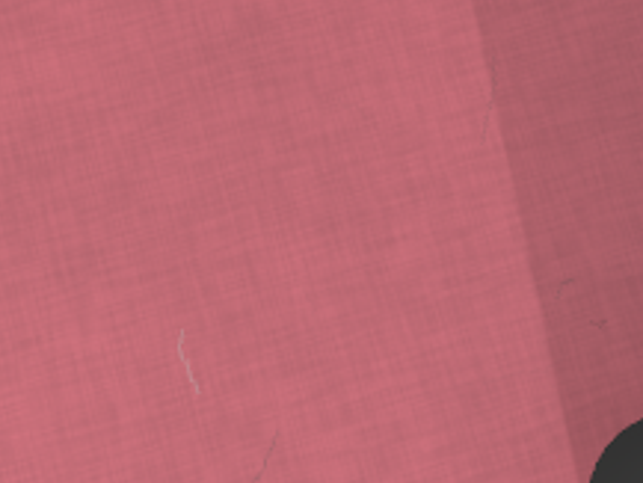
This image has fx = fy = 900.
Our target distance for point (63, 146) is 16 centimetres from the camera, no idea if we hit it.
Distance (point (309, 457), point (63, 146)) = 9 centimetres
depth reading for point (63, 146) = 22 centimetres
